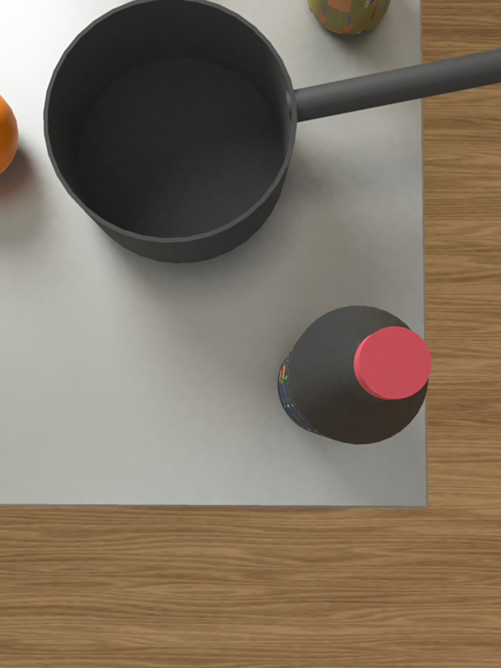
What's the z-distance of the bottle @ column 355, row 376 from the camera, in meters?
0.377 m
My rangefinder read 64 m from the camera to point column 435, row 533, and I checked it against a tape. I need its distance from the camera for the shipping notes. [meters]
I think there's been a mix-up: it looks like 1.243 m, not 64 m.
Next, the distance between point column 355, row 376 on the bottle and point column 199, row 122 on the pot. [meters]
0.355 m
